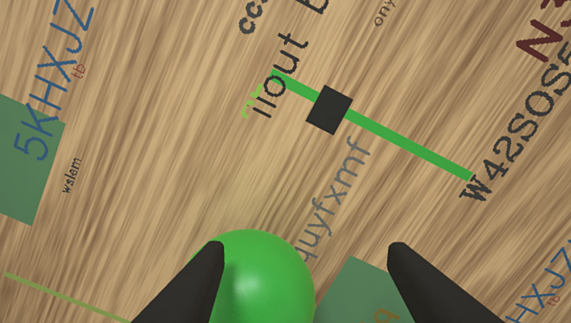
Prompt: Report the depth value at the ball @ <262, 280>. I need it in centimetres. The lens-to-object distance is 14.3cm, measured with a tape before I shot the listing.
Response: 14.3

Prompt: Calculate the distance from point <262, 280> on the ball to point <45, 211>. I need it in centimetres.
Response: 13.5

